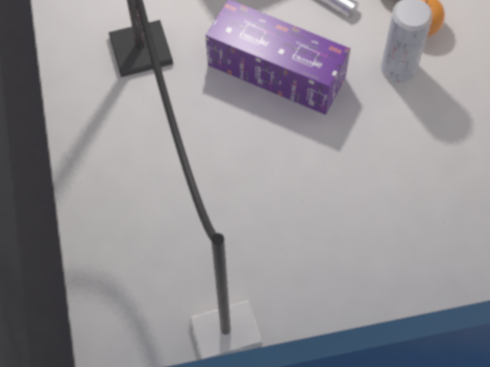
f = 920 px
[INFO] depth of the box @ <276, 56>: 1.26 m
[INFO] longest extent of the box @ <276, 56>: 0.2 m
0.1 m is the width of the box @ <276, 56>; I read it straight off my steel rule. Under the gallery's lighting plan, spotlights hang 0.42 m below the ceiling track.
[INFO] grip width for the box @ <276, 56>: 0.1 m
